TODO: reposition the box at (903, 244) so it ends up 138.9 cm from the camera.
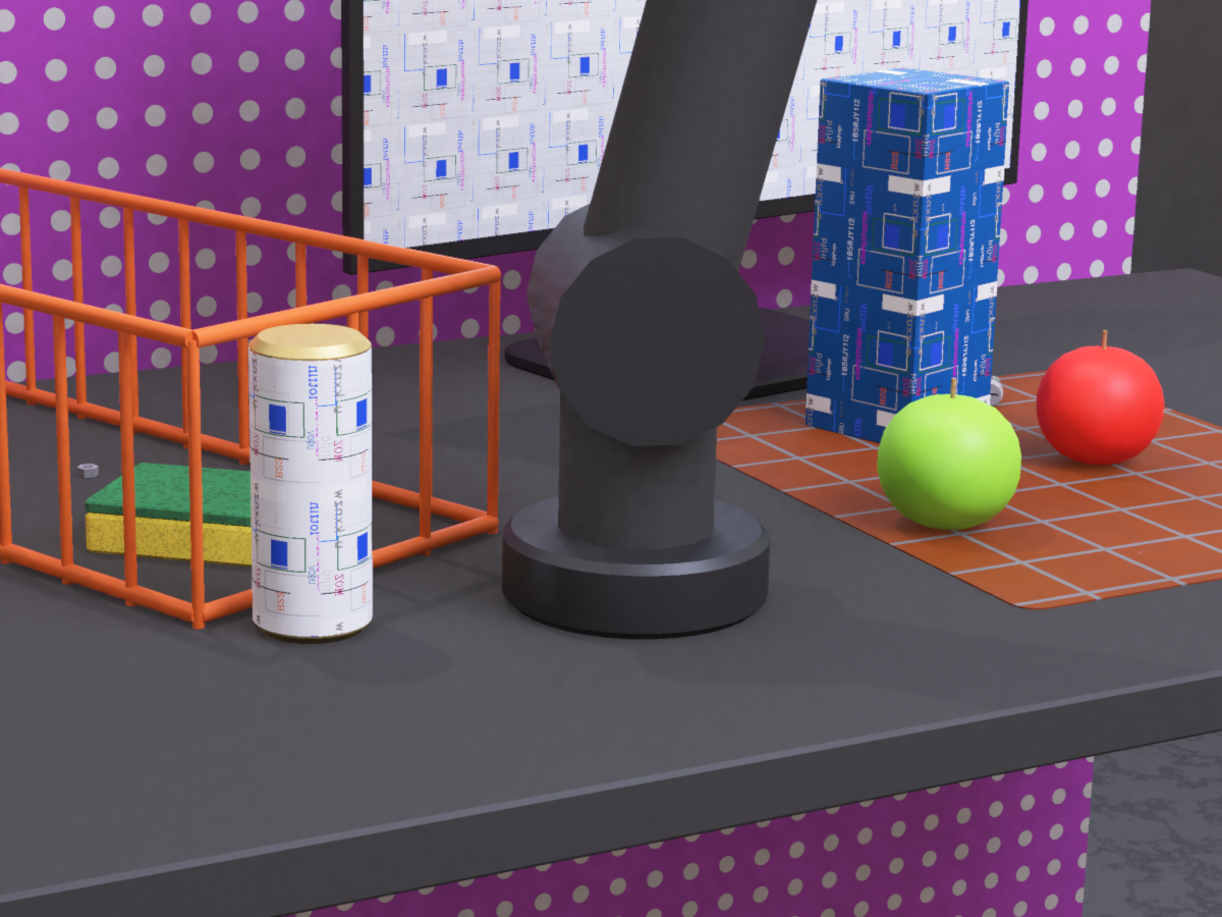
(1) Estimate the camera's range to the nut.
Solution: 142.2 cm, roughly.
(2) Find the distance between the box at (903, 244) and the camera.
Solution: 148.3 cm from the camera.
